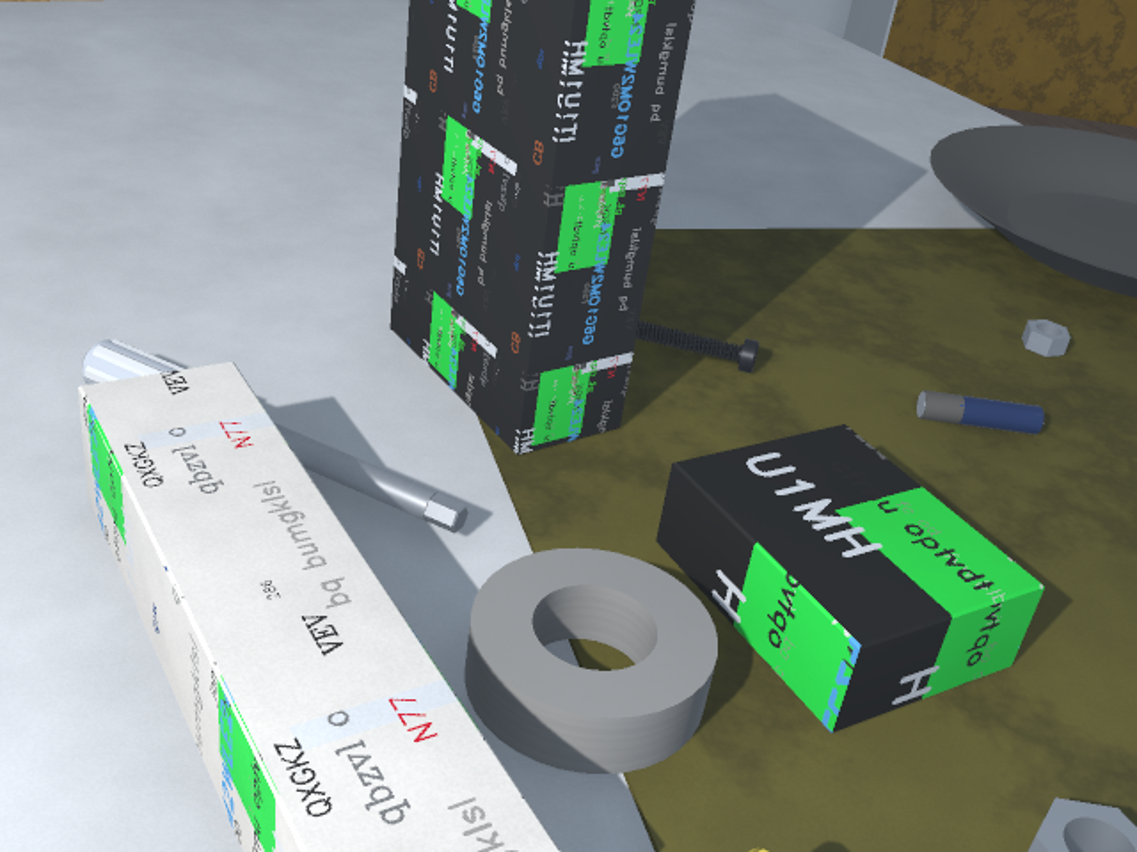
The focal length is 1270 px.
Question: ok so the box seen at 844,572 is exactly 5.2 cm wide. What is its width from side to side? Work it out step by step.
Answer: Physical size = 5.2 cm (given)
Answer: 5.2 cm
